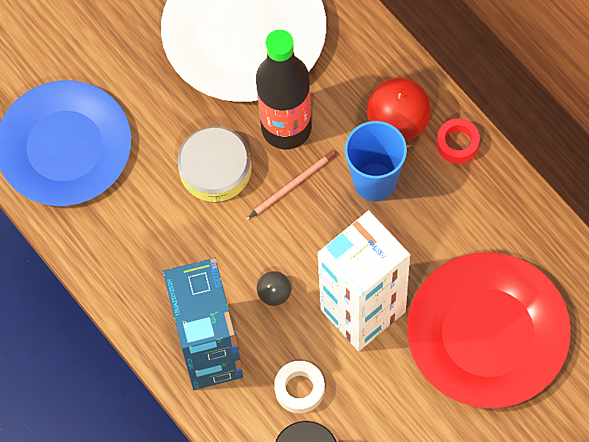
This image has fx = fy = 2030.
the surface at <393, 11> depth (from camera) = 2.95 m
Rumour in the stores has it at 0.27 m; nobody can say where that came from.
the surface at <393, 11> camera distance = 2.95 m
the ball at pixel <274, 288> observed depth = 2.29 m
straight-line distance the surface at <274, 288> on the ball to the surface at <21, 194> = 0.32 m
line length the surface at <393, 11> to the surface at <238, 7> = 0.53 m
